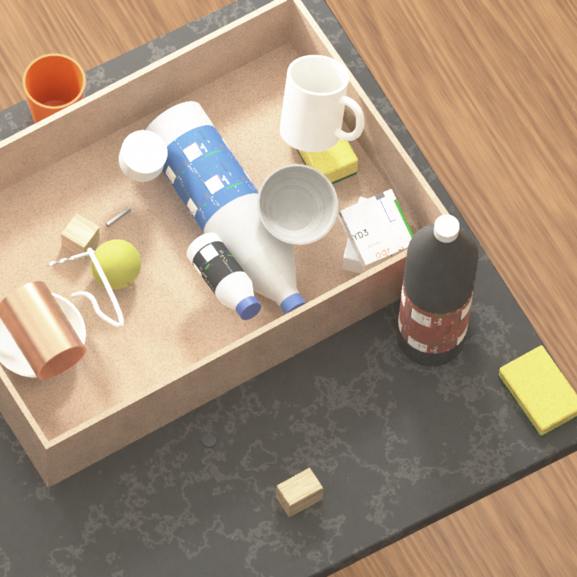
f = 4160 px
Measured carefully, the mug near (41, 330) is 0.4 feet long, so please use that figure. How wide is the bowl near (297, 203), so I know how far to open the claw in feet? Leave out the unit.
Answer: 0.3
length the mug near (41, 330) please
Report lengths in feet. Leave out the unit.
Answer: 0.4
